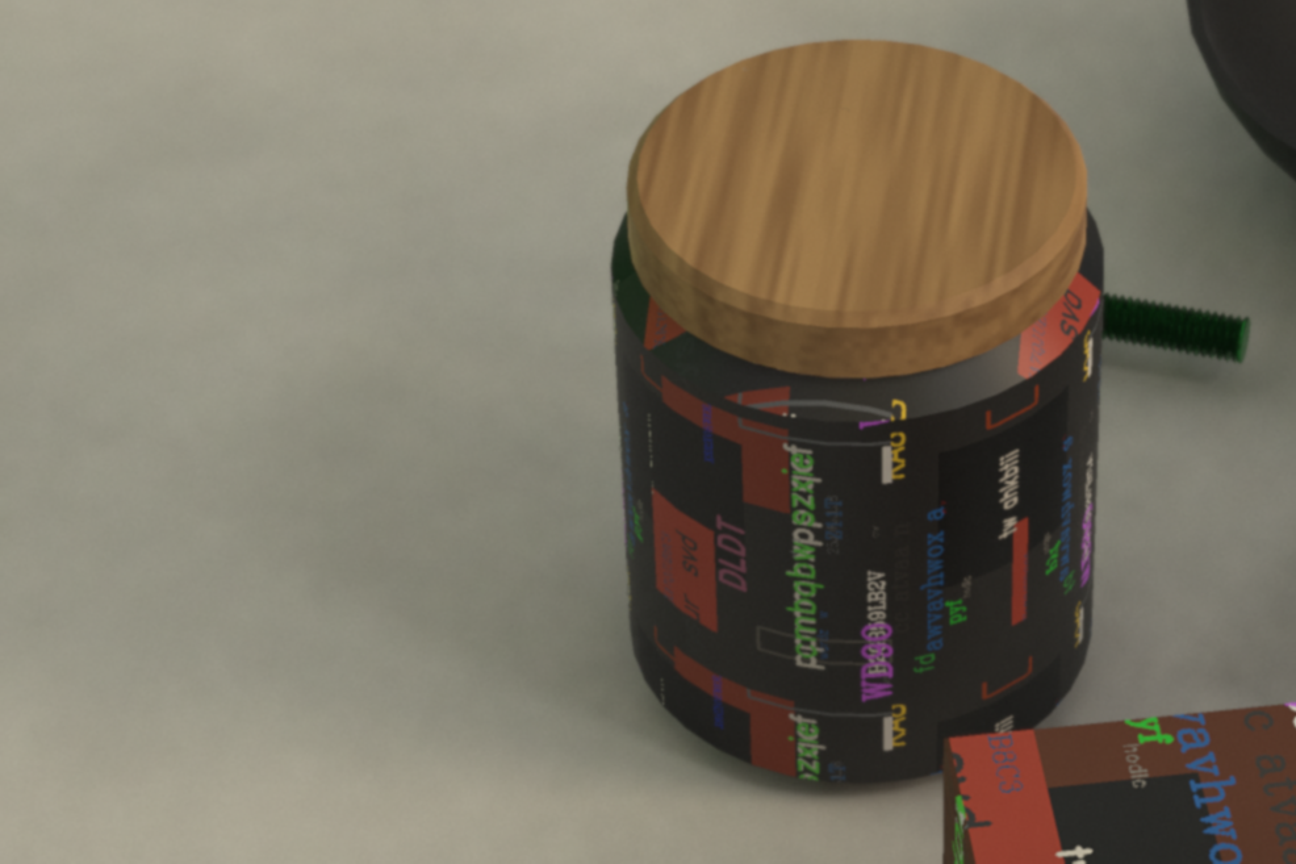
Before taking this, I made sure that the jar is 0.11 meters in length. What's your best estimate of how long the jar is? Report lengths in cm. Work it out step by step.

Physical size = 11.0 cm, as given
So the length is 11.0 cm.
